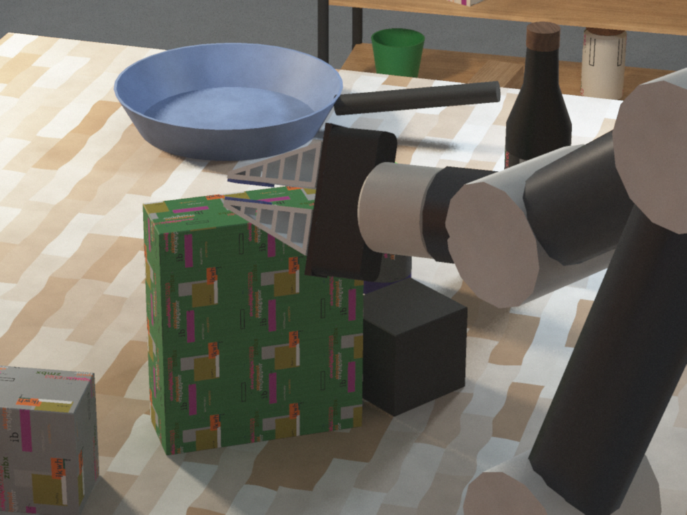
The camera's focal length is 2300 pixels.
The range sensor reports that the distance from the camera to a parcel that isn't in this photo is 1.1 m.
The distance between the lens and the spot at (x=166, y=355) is 1.78 m.
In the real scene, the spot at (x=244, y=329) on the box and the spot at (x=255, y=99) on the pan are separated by 0.72 m, point to point.
